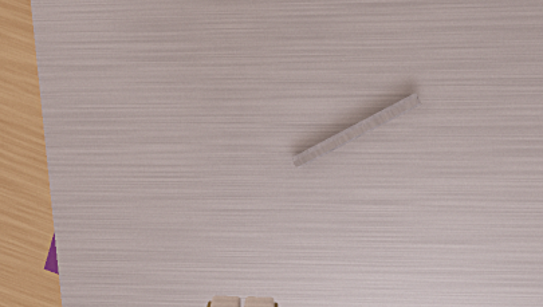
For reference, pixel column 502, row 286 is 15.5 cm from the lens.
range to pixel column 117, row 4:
14.6 cm.
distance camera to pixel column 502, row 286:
15.5 cm.
